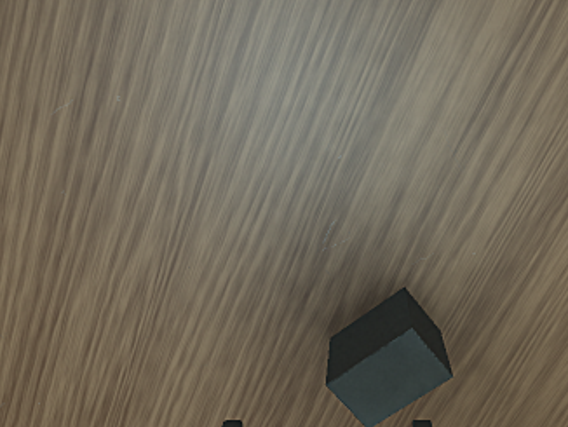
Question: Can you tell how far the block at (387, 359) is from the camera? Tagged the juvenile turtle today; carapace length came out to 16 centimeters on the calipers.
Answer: 22.4 centimeters

